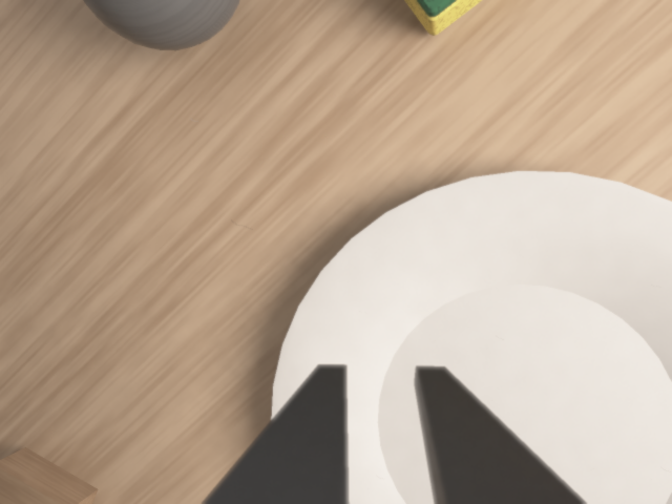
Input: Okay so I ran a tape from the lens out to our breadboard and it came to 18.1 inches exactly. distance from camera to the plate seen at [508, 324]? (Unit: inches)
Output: around 8.1 inches
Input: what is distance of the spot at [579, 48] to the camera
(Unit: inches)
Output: around 8 inches
